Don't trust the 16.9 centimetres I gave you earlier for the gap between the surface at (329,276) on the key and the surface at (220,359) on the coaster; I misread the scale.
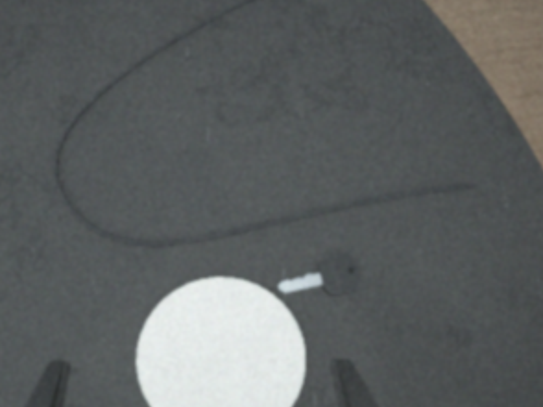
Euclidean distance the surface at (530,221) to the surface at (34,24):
47.1 centimetres
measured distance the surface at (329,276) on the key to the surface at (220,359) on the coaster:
8.4 centimetres
